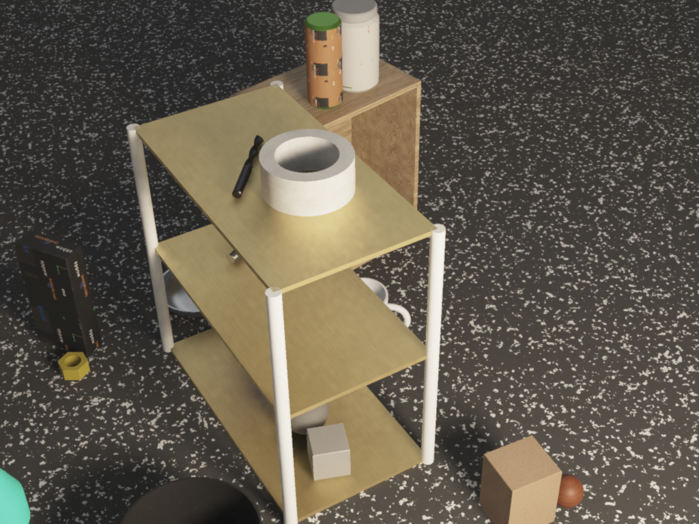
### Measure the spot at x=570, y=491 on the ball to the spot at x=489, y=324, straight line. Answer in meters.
0.37

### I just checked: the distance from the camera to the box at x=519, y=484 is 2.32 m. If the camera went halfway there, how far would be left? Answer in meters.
1.16

